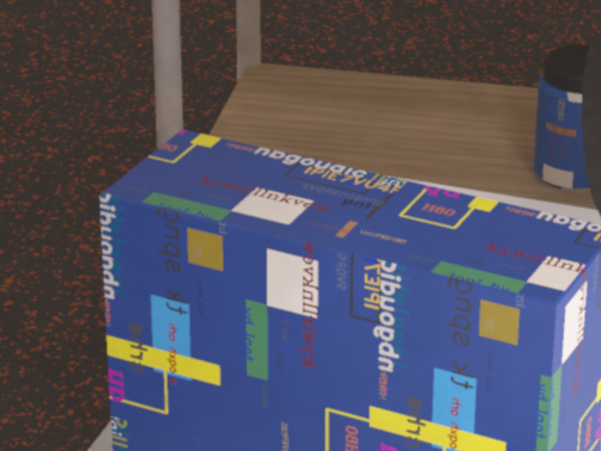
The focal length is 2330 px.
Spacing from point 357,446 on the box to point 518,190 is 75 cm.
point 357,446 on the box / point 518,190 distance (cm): 75
